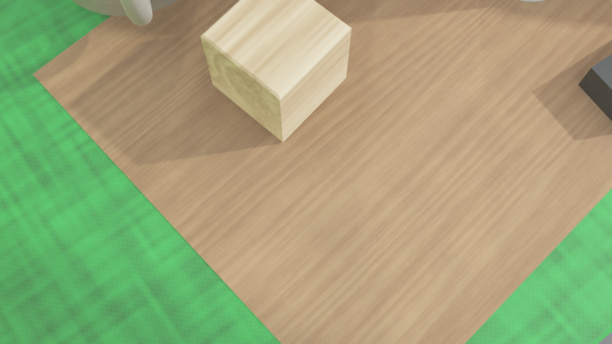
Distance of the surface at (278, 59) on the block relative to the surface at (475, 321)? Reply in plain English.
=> From the surface at (278, 59) on the block to the surface at (475, 321) it is 139 millimetres.
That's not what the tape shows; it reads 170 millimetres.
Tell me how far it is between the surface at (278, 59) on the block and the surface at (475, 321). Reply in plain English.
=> Going straight from the surface at (278, 59) on the block to the surface at (475, 321) covers 170 millimetres.
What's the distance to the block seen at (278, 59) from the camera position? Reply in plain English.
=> The block seen at (278, 59) is at a depth of 358 millimetres.
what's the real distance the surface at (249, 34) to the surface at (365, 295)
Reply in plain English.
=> Measured point to point, the surface at (249, 34) and the surface at (365, 295) are 150 millimetres apart.
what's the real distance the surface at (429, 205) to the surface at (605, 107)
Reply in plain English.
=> A straight line from the surface at (429, 205) to the surface at (605, 107) would be 120 millimetres long.
